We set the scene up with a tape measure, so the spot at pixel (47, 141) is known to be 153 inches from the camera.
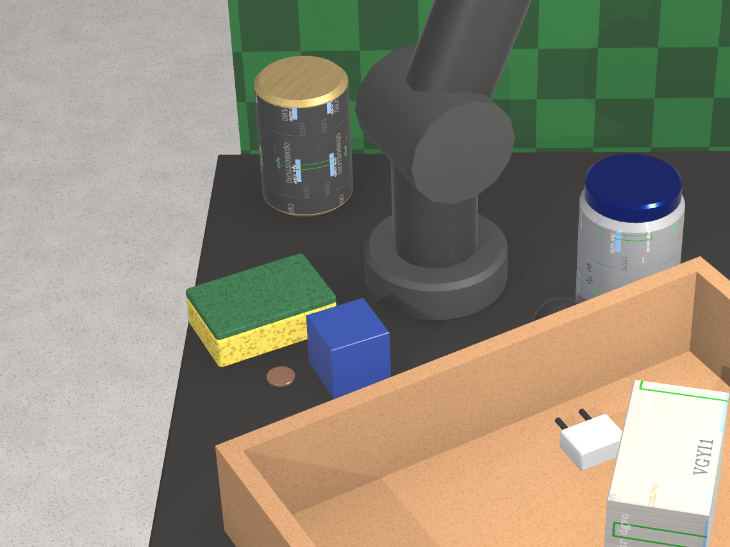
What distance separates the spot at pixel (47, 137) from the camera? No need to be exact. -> about 154 inches
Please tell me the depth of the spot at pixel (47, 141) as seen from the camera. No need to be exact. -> 153 inches
